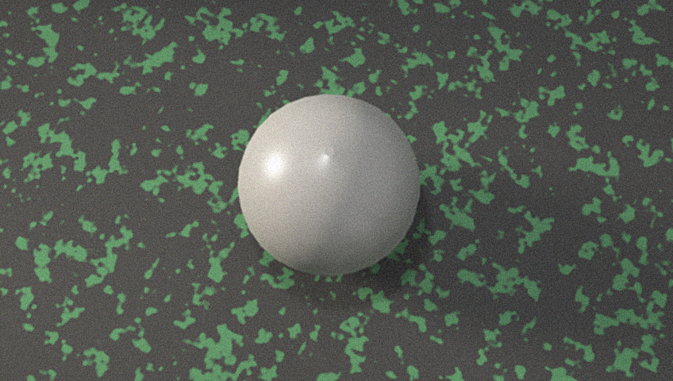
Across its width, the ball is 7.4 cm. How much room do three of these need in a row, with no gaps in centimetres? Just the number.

22.2

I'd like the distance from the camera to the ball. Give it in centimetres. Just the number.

34.9

